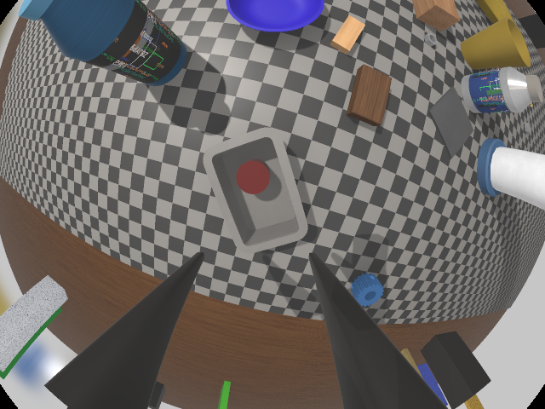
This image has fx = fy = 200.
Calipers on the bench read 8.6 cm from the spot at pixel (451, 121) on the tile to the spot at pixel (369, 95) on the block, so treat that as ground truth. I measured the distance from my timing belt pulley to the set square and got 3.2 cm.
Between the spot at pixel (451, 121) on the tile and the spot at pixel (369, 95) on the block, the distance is 8.6 cm.
